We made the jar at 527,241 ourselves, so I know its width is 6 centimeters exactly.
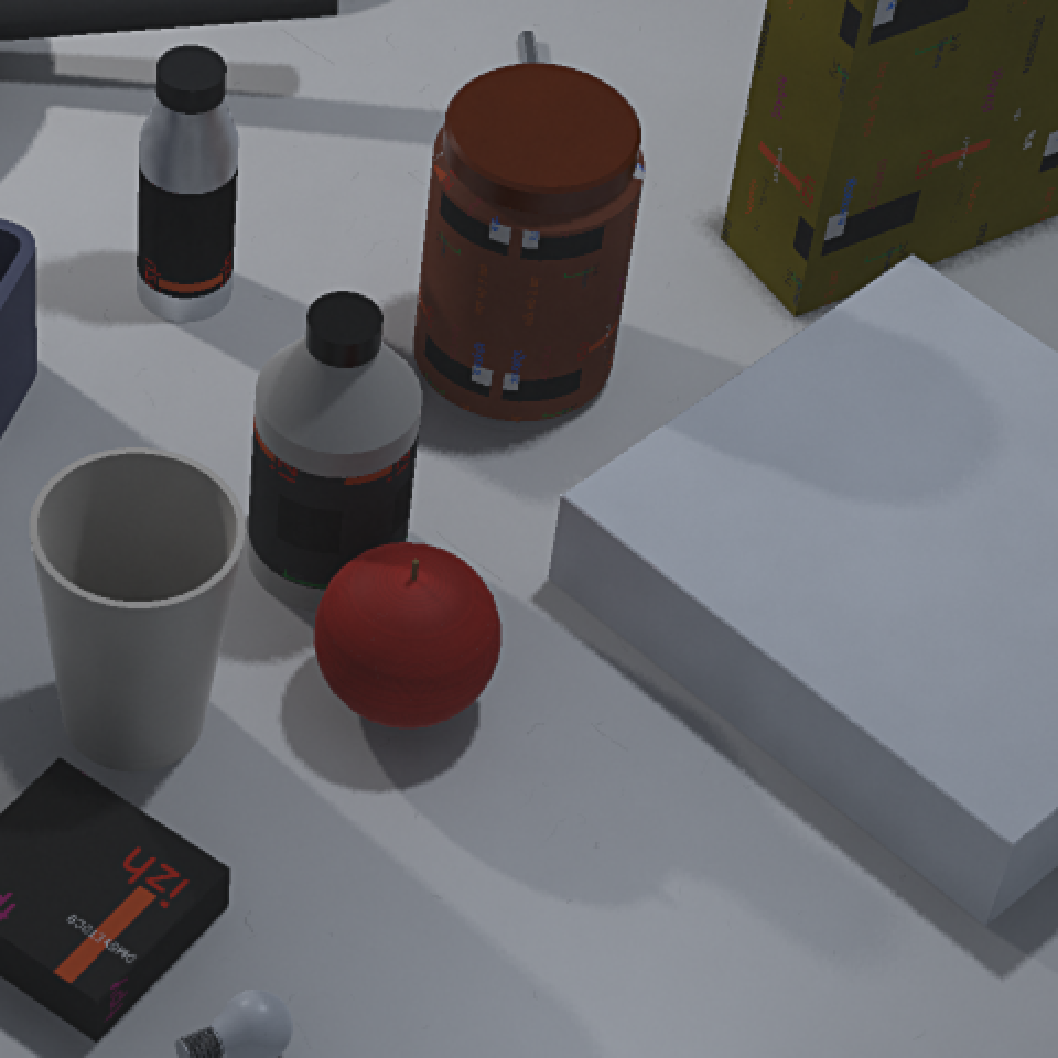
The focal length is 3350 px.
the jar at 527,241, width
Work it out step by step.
True size = 6.0 cm (as stated)
So the width is 6.0 cm.
